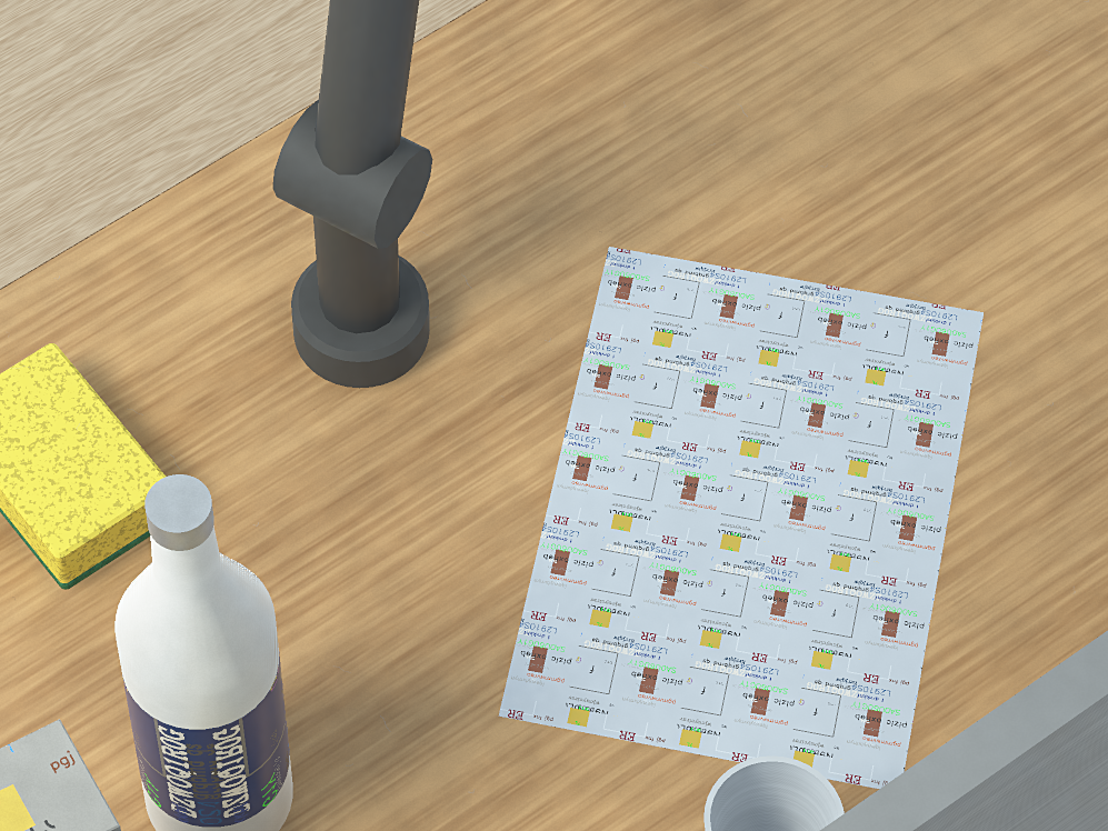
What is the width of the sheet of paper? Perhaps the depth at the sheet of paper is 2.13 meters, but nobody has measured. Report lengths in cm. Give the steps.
Distance ~ 209.7 cm
Edge pixels: (554, 480), (942, 552)
Apparent size = sqrt((942 - 554)**2 + (552 - 480)**2) = 395 px
Focal length ~ 3930 px
True size = distance * apparent size / focal length = 209.7 * 395 / 3930 = 21.1 cm
